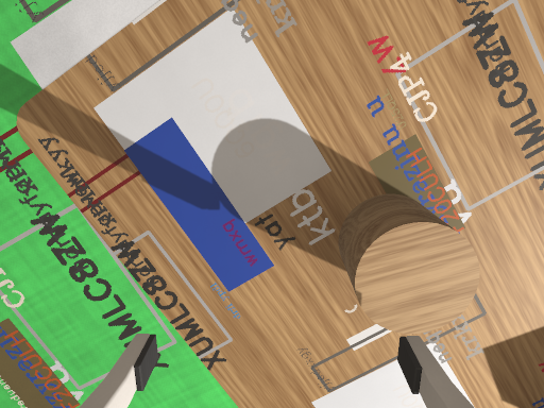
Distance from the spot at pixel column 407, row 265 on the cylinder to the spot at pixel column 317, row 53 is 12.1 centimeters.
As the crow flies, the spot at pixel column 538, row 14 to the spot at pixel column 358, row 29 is 9.4 centimeters.
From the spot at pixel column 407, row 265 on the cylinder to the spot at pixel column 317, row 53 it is 12.1 centimeters.
